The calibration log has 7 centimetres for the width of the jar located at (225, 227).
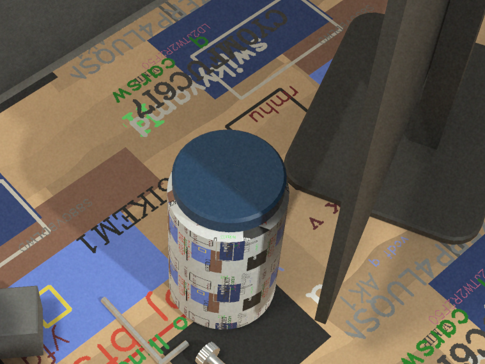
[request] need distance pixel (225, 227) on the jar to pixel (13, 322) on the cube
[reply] about 16 centimetres
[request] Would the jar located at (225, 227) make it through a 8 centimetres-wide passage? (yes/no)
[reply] yes
